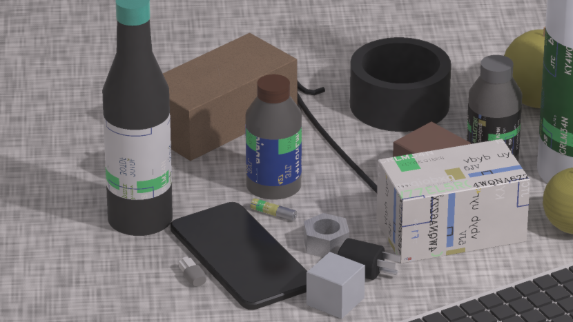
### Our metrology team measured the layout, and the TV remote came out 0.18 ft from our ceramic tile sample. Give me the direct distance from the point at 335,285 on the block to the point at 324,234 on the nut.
approx. 0.4 ft

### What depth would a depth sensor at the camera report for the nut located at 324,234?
approx. 8.3 ft

